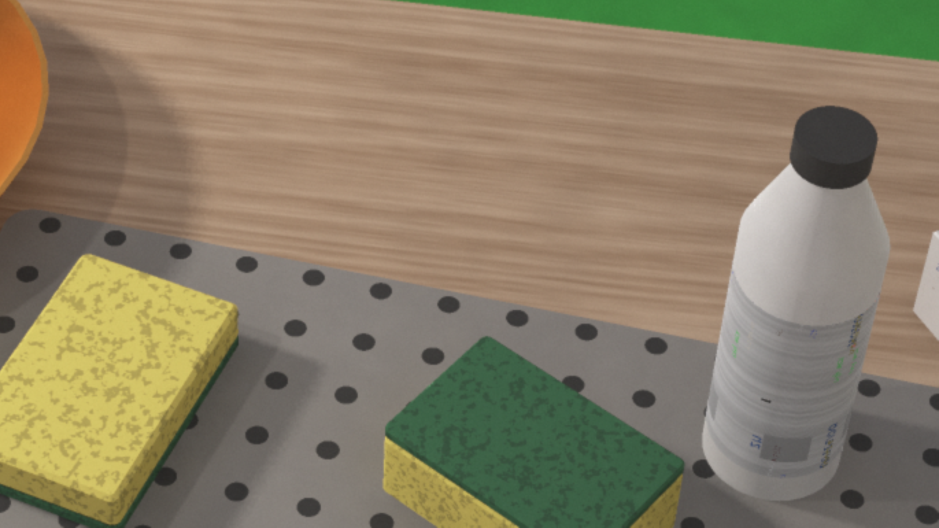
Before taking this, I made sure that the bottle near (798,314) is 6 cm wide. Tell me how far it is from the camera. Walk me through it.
Actual span = 6.0 cm (as stated)
Edge pixels: (728, 288), (873, 317)
Span in the image = sqrt((873 - 728)**2 + (317 - 288)**2) = 148 px
Focal length ~ 2580 px
Distance from the camera = focal length * actual span / span in the image = 2580 * 6.0 / 148 = 104.6 cm
